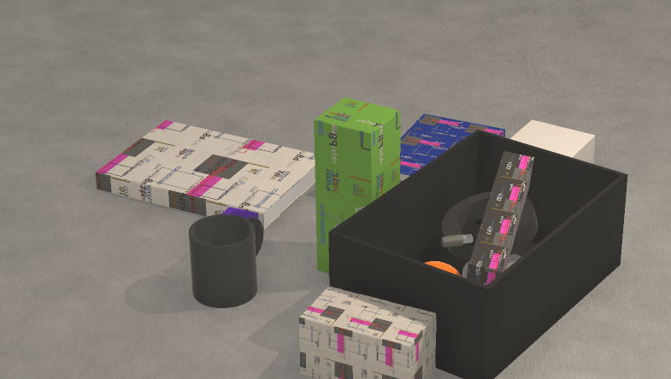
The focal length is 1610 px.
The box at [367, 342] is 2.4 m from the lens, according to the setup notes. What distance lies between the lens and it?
2.4 m
